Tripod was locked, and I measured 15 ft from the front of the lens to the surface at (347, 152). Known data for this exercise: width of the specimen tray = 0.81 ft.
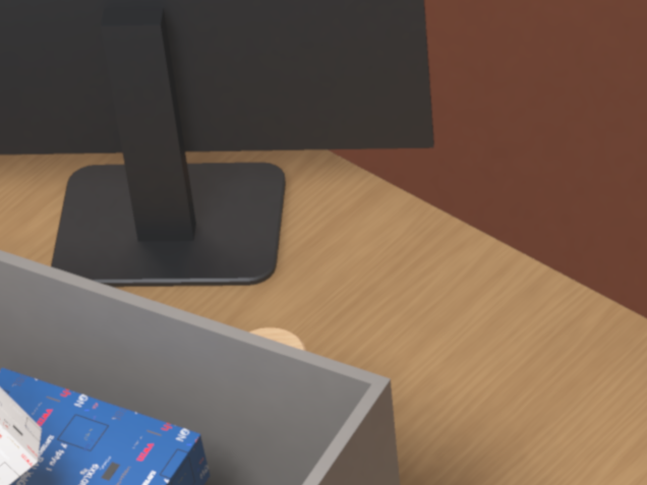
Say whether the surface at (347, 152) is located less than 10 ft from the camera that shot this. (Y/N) N.
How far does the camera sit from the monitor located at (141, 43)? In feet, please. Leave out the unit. 10
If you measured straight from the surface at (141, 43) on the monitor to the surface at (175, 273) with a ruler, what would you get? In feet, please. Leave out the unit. 1
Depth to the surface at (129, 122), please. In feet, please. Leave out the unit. 10
